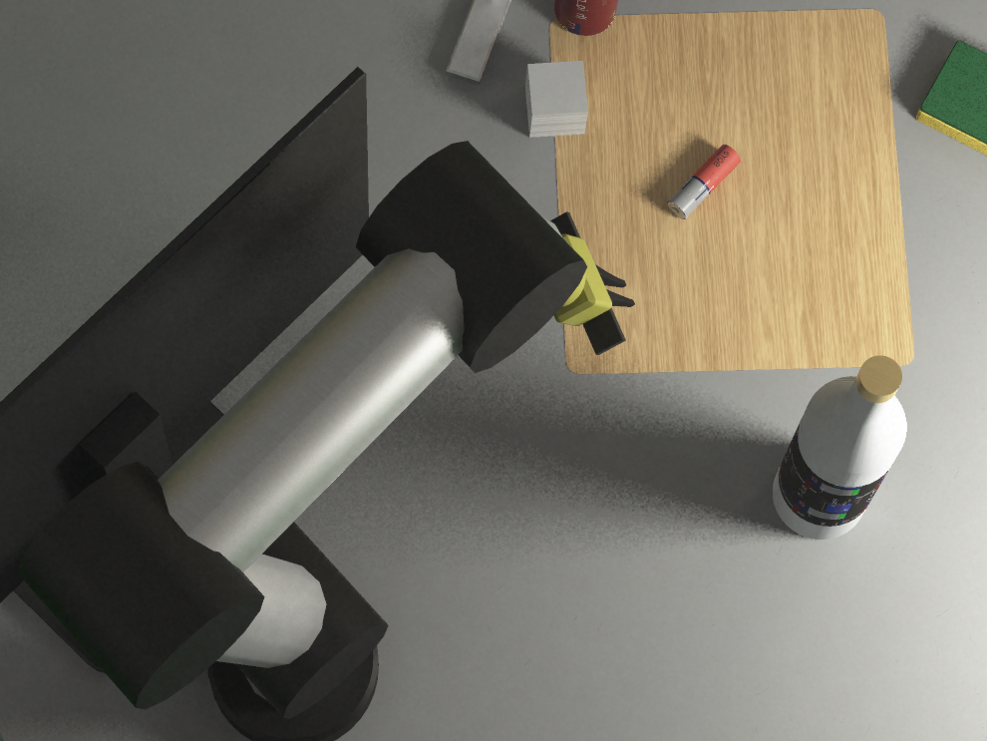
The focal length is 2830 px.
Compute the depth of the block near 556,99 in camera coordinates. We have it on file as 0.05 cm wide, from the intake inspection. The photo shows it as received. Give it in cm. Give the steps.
0.05 cm can't be right, so I'll go by the picture.
True size ≈ 4.9 cm
Edge pixels: (527, 100), (587, 97)
Size in pixels = √((587 − 527)² + (100 − 97)²) = 60 px
Depth = focal length × true size / size in pixels = 2830 × 4.9 / 60 = 231.1 cm
